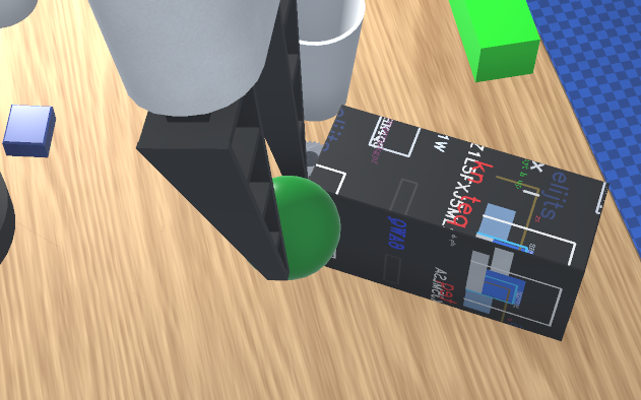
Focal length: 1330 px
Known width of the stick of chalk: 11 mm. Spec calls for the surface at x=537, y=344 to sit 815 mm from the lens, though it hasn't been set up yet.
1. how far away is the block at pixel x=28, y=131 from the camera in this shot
913 mm
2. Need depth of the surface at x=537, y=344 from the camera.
848 mm
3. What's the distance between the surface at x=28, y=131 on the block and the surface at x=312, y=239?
467 mm
